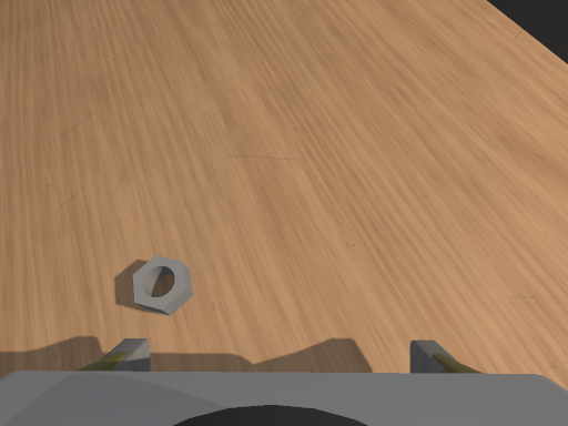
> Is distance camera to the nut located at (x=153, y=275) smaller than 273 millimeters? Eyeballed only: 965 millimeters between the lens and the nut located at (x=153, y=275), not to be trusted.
Yep
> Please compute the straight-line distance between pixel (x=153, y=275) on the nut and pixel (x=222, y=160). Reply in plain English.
The 3D distance between pixel (x=153, y=275) on the nut and pixel (x=222, y=160) comes to 85 millimeters.
